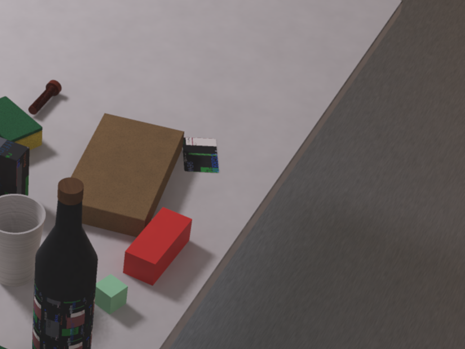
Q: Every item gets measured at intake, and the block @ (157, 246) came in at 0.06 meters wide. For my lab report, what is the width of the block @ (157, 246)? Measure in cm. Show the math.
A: True span ≈ 6.0 cm (given)
No estimate is needed, so the answer is 6.0 cm.
